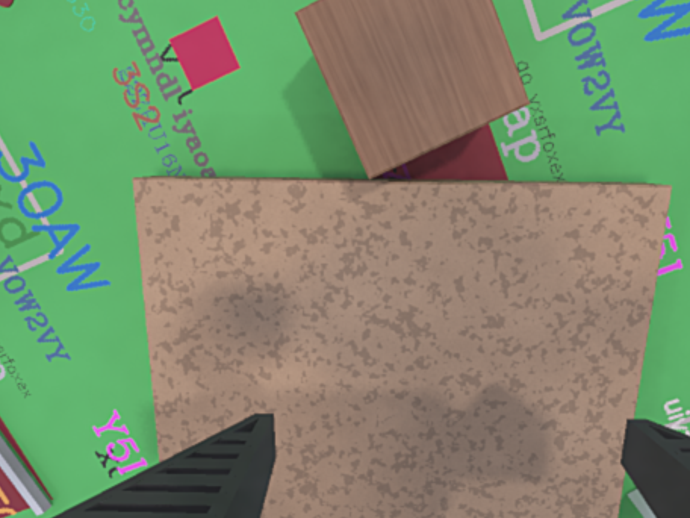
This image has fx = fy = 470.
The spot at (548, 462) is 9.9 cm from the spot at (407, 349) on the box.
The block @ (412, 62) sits 17.3 cm from the camera.
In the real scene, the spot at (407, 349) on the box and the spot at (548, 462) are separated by 9.9 cm, point to point.
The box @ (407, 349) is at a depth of 23.7 cm.
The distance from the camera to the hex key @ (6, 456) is 28.9 cm.
